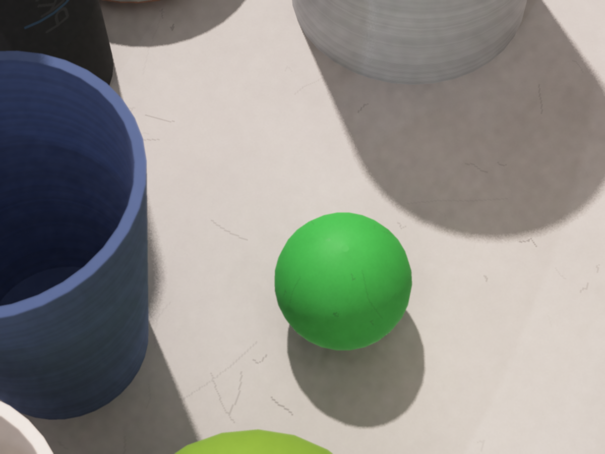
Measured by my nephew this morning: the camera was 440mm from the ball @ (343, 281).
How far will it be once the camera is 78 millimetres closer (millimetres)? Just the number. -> 362
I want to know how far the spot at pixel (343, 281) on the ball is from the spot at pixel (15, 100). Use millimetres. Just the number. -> 144
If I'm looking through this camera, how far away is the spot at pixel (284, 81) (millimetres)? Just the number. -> 557
